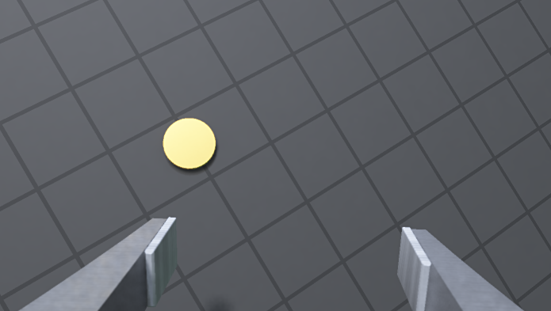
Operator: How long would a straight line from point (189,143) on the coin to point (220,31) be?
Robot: 4.6 cm
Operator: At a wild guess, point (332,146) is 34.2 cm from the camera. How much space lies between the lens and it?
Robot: 18.2 cm
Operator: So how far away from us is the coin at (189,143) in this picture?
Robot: 17.1 cm
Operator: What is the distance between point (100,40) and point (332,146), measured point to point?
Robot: 9.4 cm
